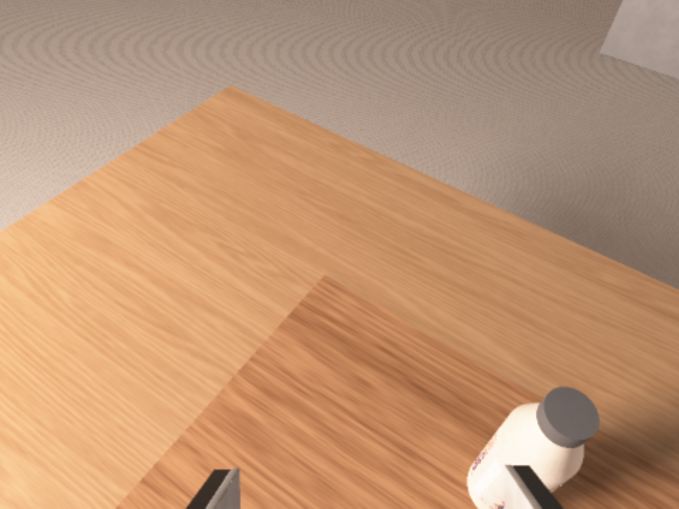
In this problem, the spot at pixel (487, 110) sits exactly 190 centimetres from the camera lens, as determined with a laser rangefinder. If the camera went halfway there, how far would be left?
95 centimetres
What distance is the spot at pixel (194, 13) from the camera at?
231.2 centimetres
